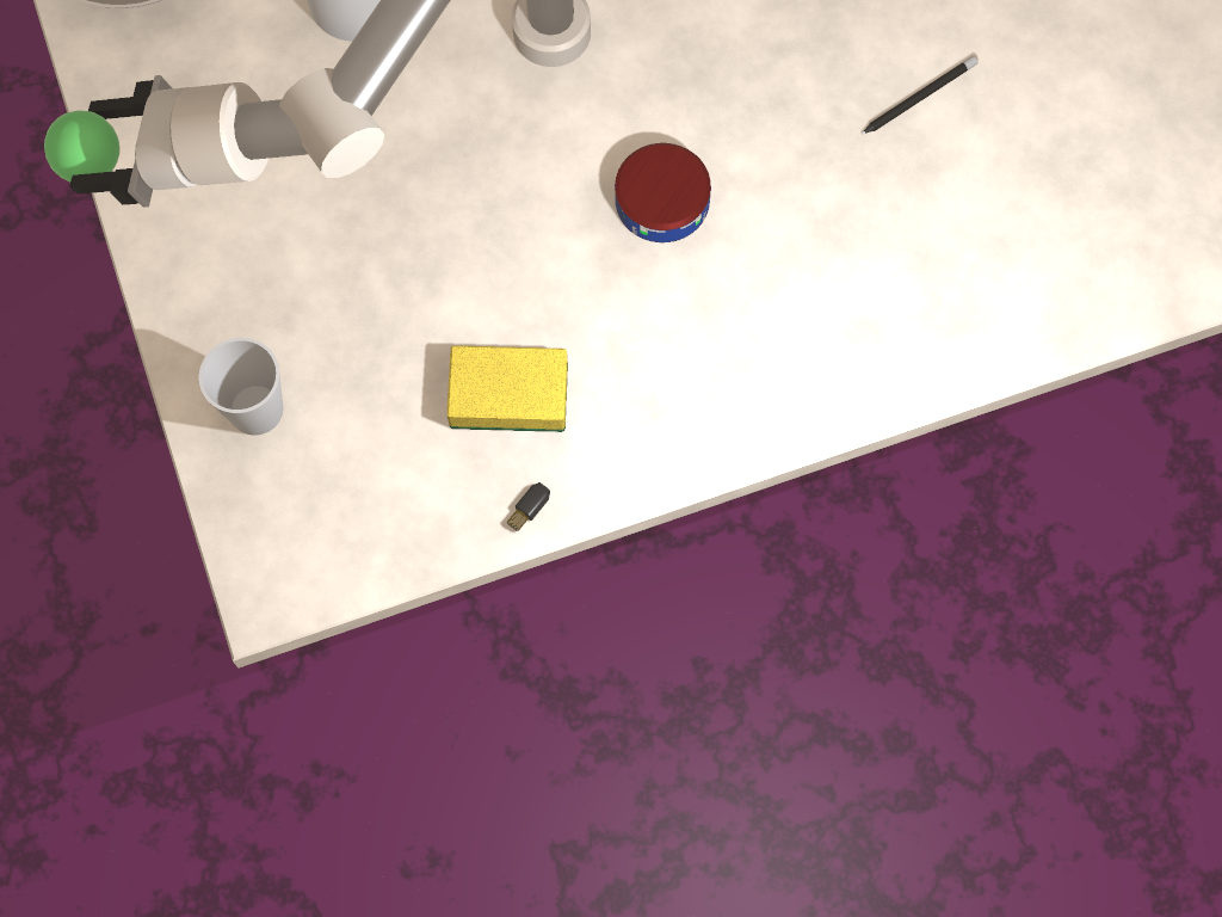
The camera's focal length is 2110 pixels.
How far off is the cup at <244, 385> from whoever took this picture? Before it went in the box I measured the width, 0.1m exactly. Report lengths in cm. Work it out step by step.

Actual span ≈ 10.0 cm (as stated)
Endpoints: (212, 348), (281, 417)
Apparent span = √((281 - 212)² + (417 - 348)²) = 98 px
Distance from the camera = focal length × actual span / apparent span = 2110 × 10.0 / 98 = 215.3 cm
